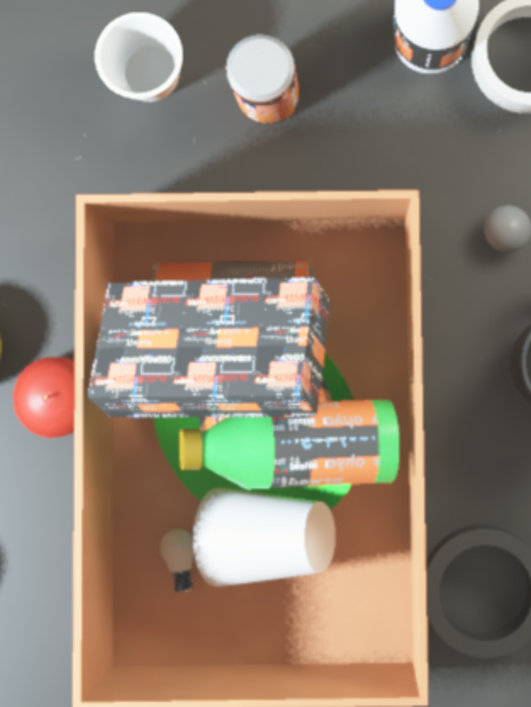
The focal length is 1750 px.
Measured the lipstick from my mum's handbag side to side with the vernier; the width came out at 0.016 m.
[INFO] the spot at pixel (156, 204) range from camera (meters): 1.35
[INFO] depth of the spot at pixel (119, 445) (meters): 1.5
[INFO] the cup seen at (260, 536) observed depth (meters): 1.39
